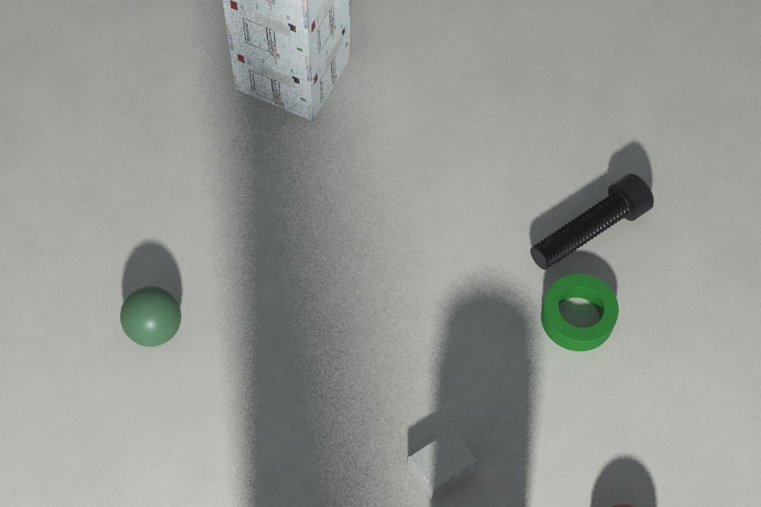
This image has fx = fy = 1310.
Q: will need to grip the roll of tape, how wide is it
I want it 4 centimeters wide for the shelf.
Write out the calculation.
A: Depth ≈ 91.8 cm
Endpoints: (544, 300), (615, 324)
Apparent size = √((615 - 544)² + (324 - 300)²) = 75 px
True size = depth · apparent size / focal length = 91.8 · 75 / 1310 = 5.3 cm
